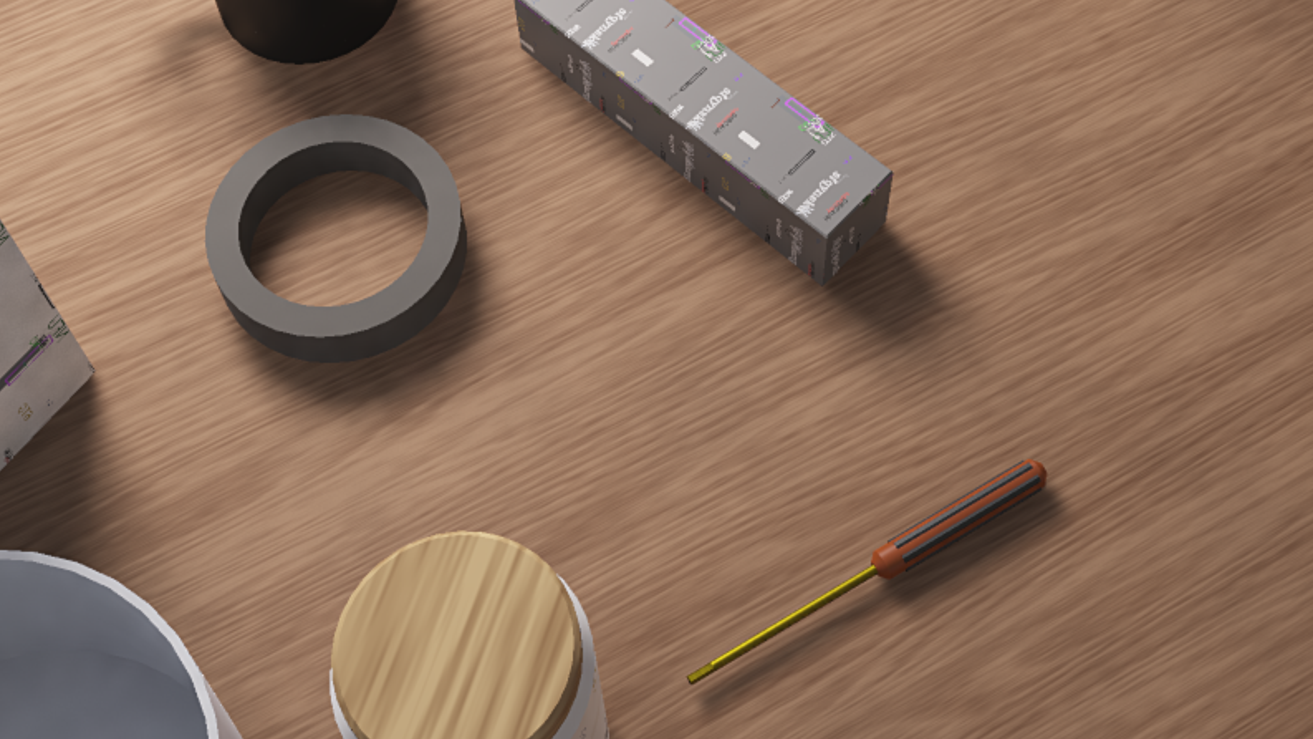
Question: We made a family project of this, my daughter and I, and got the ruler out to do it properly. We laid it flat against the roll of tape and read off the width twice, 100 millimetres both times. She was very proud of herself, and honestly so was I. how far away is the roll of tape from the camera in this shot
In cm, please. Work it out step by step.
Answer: Real size = 10.0 cm (from the question)
Edges: (221, 290), (456, 185)
Size in pixels = sqrt((456 - 221)^2 + (290 - 185)^2) = 257 px
Focal length ≈ 1990 px
Depth = focal length * real size / size in pixels = 1990 * 10.0 / 257 = 77.4 cm
